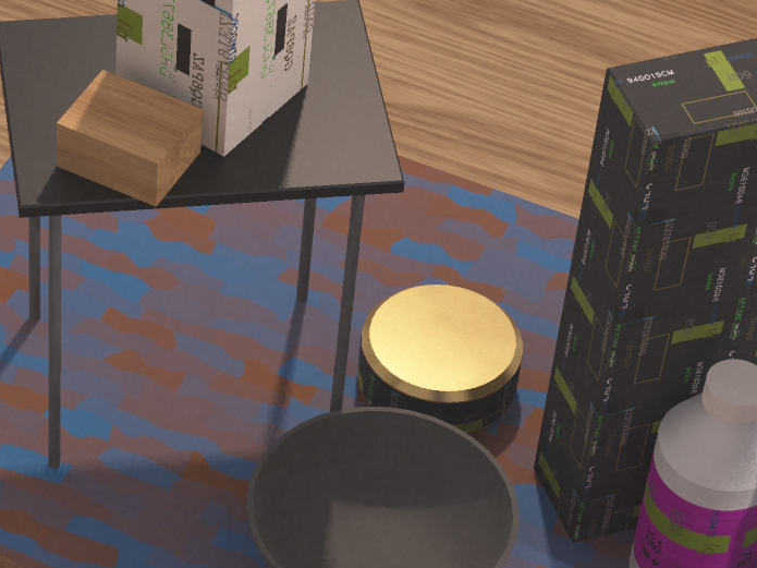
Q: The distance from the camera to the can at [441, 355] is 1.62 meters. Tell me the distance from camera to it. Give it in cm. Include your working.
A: Depth ≈ 162.0 cm (given)
So the depth is 162.0 cm.
